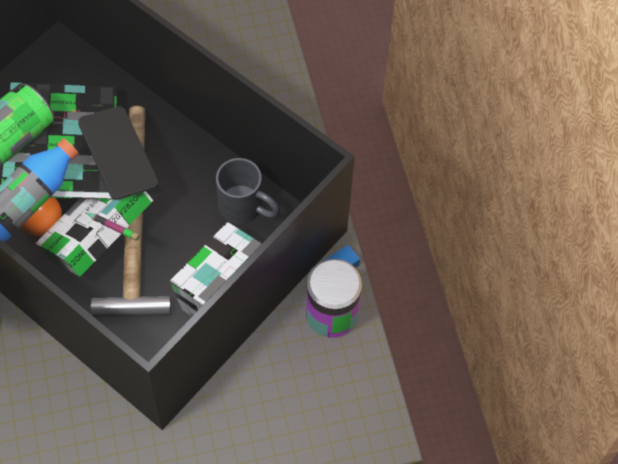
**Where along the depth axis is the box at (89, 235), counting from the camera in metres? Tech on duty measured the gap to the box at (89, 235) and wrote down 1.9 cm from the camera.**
About 1.86 m, going by the photo. Is 1.9 cm a typo?

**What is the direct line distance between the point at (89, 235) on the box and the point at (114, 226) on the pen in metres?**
0.04 m

